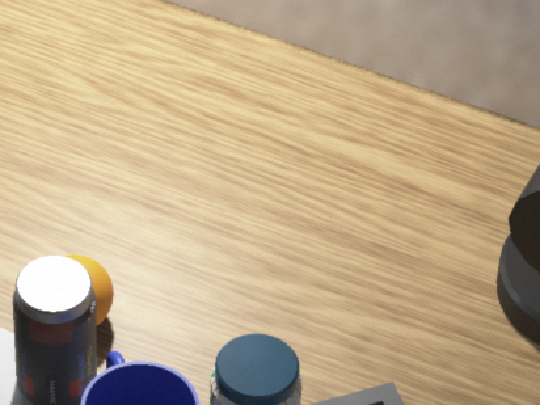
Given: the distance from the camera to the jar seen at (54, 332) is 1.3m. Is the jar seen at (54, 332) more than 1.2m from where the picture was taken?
Yes.
